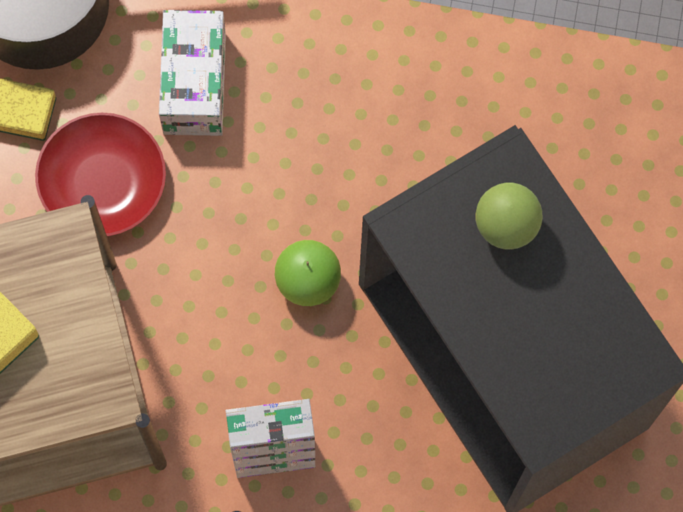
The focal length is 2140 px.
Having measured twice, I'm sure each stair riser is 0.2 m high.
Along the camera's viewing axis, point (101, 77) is 2.5 m out.
